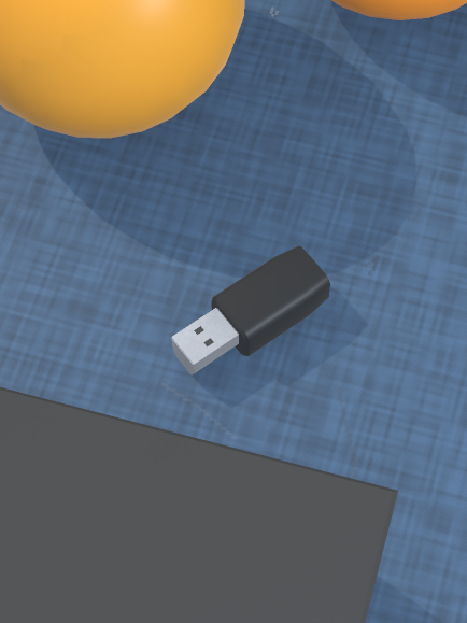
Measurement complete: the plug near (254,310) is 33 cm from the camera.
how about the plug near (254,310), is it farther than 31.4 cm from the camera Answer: yes
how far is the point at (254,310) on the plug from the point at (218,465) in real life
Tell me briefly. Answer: I get 6.8 cm.
